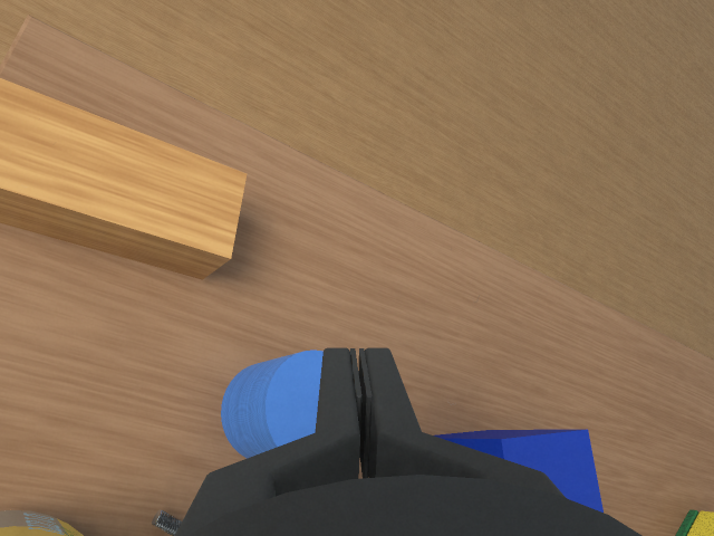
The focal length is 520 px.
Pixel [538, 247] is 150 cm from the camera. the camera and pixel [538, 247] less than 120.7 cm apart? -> No
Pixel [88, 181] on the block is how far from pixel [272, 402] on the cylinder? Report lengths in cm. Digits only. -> 8.5
